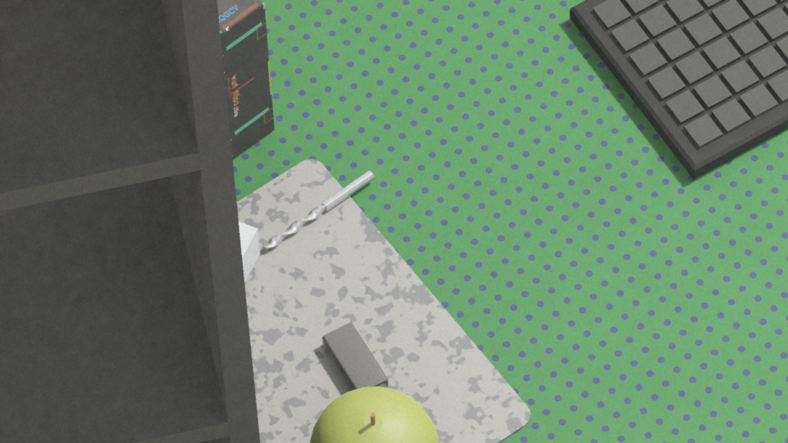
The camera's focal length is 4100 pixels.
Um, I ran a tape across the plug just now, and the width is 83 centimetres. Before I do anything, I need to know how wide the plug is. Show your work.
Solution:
83 centimetres can't be right, so I'll go by the picture.
Distance from the camera ≈ 225.8 cm
Edges: (340, 371), (370, 352)
Size in pixels = sqrt((370 - 340)^2 + (371 - 352)^2) = 36 px
Physical size = distance from the camera * size in pixels / focal length = 225.8 * 36 / 4100 = 2.0 cm
